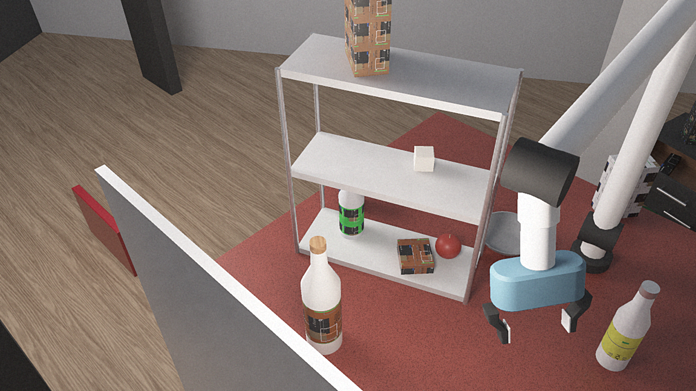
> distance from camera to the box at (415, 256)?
approx. 4.2ft
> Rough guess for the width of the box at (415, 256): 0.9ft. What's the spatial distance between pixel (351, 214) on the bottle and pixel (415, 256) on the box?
approx. 0.6ft
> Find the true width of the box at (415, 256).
approx. 0.3ft
